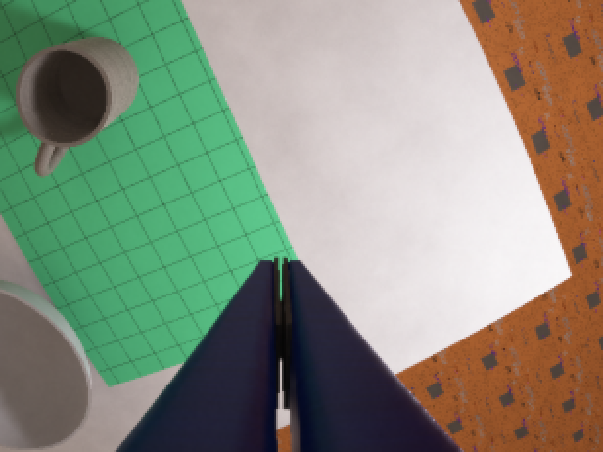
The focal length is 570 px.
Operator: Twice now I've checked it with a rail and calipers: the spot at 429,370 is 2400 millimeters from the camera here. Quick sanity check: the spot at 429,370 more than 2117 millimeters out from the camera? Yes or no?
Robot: yes
